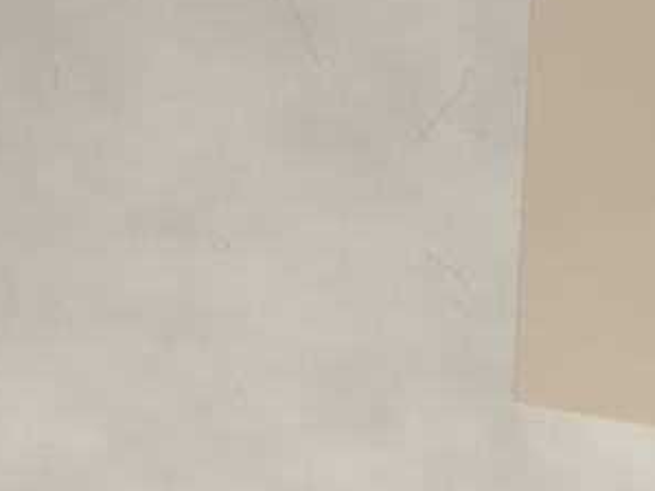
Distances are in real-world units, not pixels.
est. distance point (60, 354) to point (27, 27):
10.6cm
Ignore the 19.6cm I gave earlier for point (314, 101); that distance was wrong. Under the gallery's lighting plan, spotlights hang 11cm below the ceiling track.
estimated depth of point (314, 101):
34.2cm
